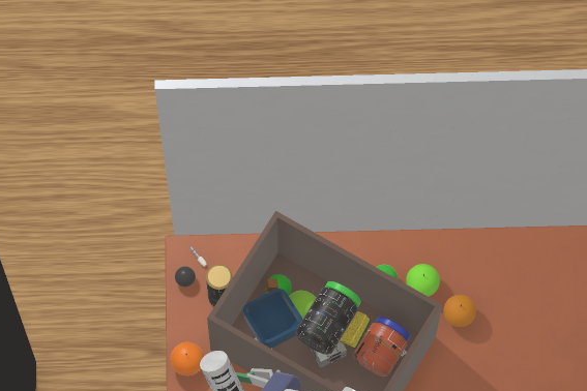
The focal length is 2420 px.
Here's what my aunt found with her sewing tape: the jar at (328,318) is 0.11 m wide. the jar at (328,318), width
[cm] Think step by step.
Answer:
True size = 11.0 cm, as given
So the width is 11.0 cm.
